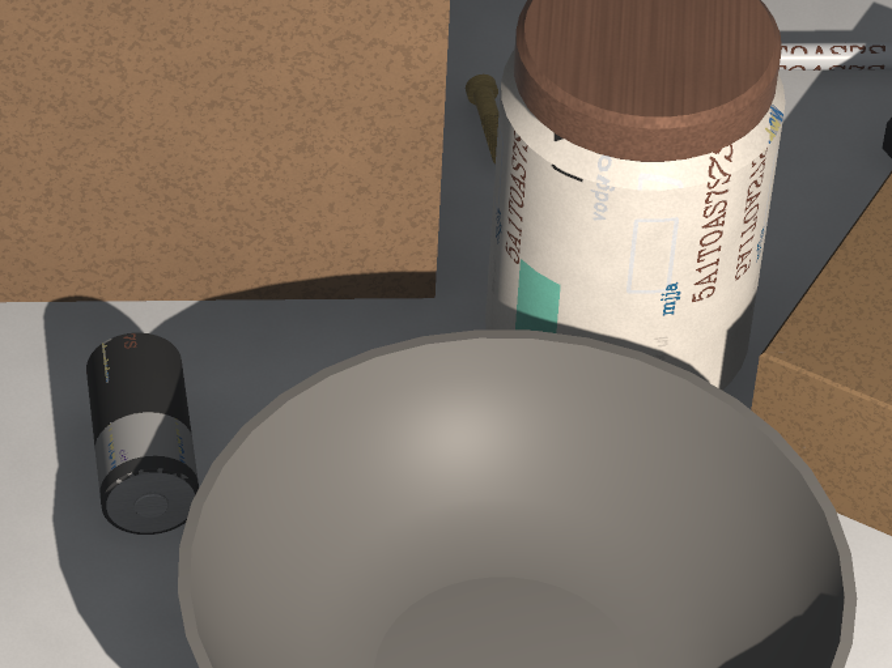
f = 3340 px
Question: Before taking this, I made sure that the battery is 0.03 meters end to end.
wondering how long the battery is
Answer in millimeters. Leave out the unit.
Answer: 30

